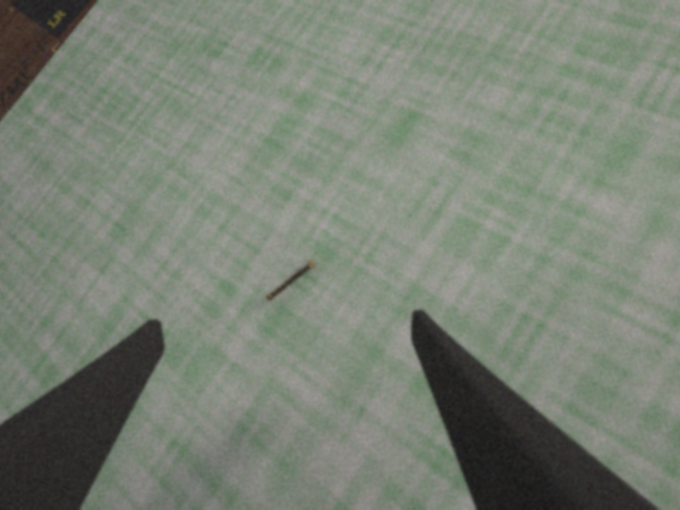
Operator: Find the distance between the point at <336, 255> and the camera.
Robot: 18.3cm.
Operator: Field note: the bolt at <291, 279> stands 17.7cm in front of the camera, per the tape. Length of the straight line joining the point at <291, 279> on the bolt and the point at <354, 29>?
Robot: 12.9cm.
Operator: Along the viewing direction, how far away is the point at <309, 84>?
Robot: 20.9cm.
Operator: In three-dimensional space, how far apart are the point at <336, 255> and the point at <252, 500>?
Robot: 9.7cm.
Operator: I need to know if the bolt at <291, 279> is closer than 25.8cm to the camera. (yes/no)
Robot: Yes.
